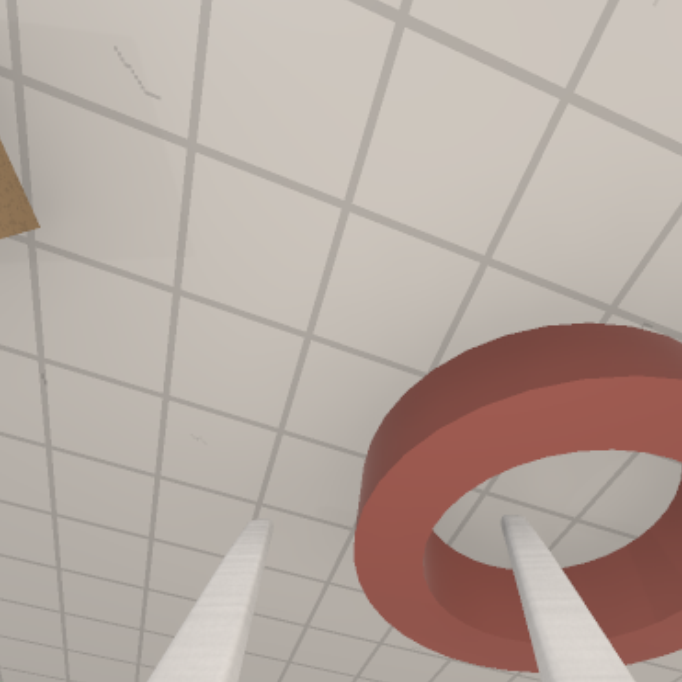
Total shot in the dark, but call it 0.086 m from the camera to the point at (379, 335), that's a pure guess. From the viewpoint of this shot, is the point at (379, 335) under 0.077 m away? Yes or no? No
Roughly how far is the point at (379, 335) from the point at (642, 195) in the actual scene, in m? 0.062 m
